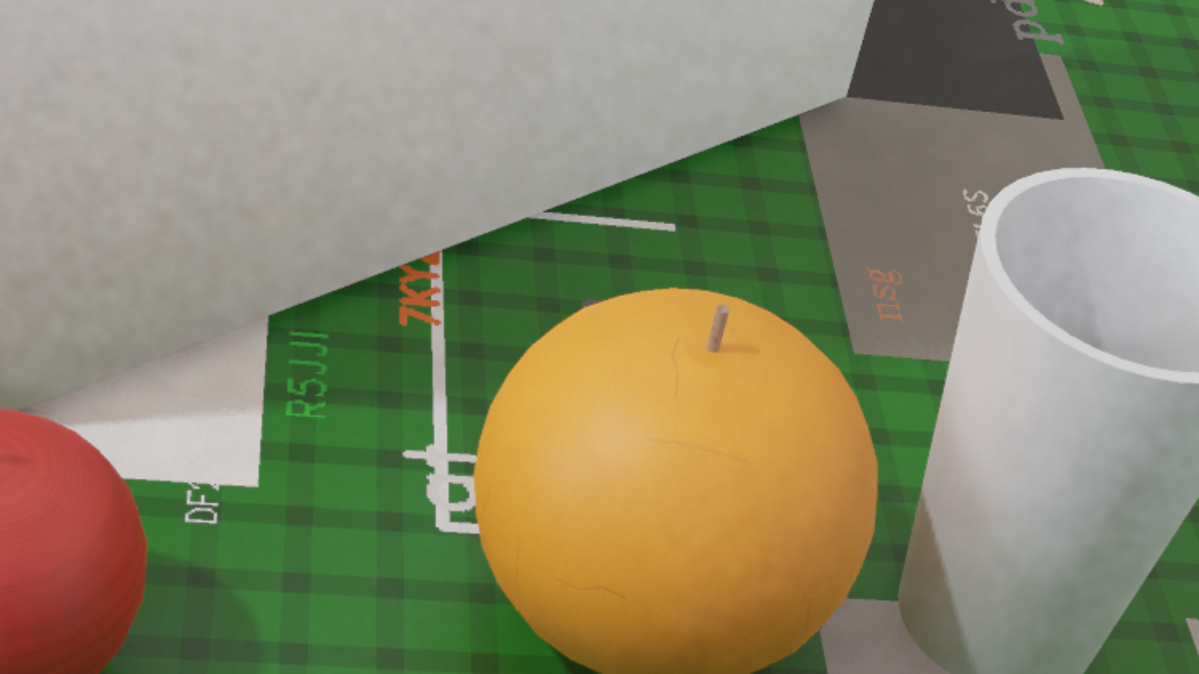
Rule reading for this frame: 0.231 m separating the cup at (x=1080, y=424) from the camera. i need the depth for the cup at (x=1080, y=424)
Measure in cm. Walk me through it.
Distance from the camera = 23.1 cm (your figure)
There's nothing to calculate: the depth is 23.1 cm.
